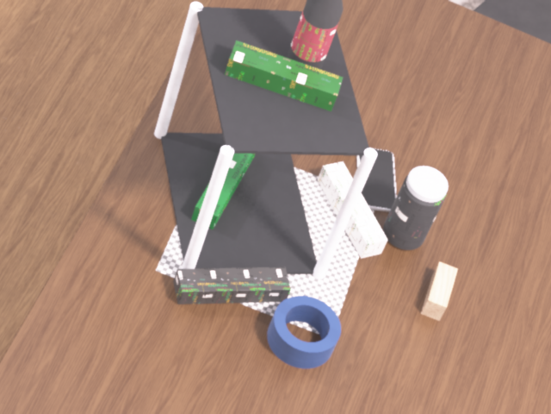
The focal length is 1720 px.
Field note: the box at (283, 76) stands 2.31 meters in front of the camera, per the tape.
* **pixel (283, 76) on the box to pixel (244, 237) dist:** 0.3 meters
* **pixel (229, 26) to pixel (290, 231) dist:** 0.33 meters
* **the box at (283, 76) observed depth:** 2.31 meters
